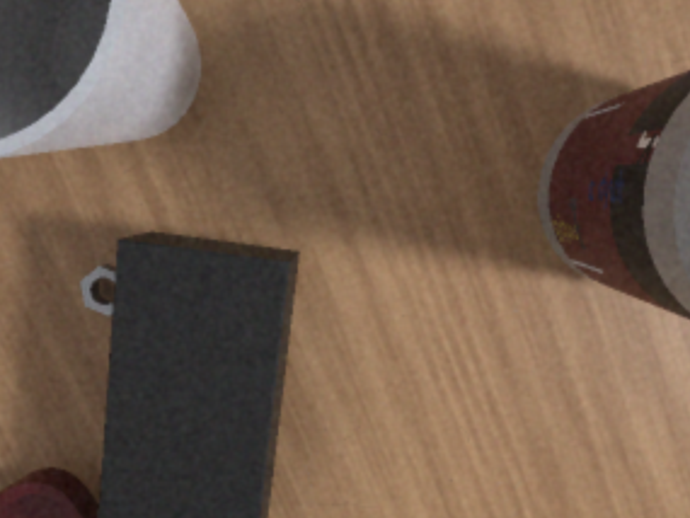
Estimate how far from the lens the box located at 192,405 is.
About 8.9 inches.

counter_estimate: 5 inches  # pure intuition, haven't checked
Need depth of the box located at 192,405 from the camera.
About 8.9 inches.

